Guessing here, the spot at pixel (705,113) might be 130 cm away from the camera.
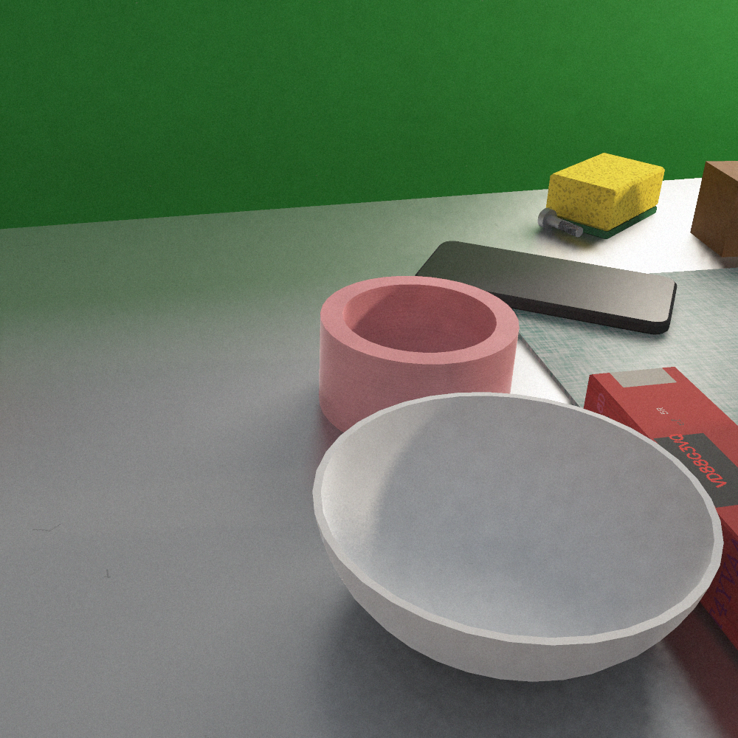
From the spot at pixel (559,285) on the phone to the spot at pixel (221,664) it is 35.4 cm.
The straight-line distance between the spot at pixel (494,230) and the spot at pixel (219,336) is 26 cm.
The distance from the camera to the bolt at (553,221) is 70.1 cm.
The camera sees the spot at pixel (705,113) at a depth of 96.4 cm.
